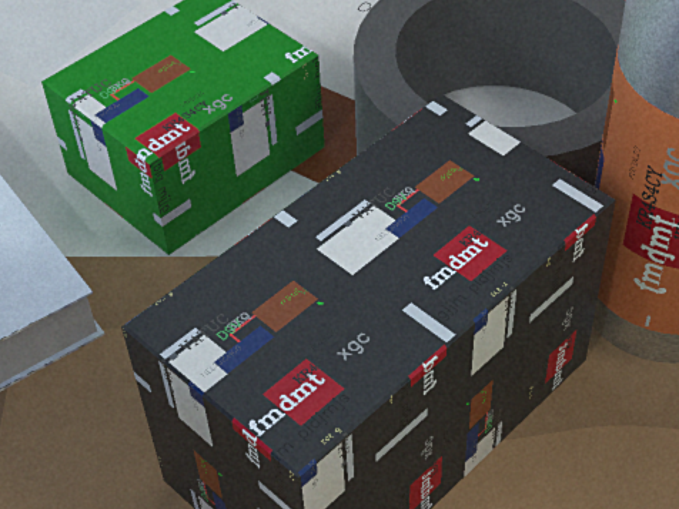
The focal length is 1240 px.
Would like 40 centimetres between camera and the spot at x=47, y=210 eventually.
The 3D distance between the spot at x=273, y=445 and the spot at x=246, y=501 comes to 4 centimetres.
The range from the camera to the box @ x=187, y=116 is 41 centimetres.
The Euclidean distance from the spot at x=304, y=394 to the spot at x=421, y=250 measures 5 centimetres.
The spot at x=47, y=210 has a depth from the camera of 45 centimetres.
